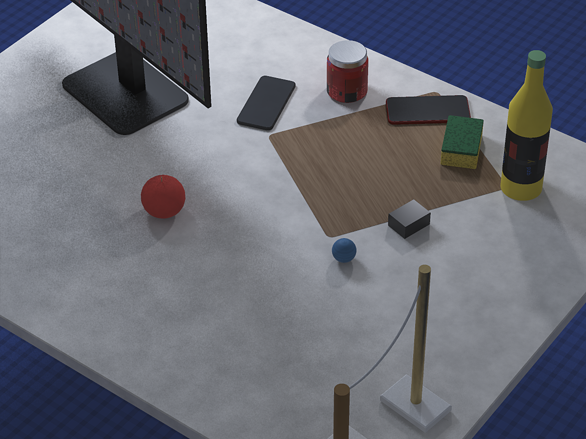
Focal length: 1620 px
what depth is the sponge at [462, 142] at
Seen from the camera, the sponge at [462, 142] lies at a depth of 2.98 meters.

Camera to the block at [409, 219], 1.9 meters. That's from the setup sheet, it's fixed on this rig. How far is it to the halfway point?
That comes to 0.95 meters.

